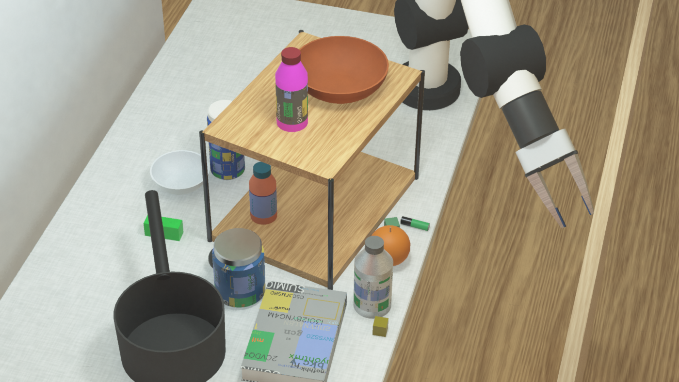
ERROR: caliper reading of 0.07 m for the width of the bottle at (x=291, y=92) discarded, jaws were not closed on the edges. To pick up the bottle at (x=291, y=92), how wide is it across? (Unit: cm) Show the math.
Distance: about 219.9 cm
Edge pixels: (275, 89), (307, 89)
Size in pixels = 307 - 275 = 32 px
Focal length: about 1400 px
Physical size = distance * size in pixels / focal length = 219.9 * 32 / 1400 = 5.0 cm
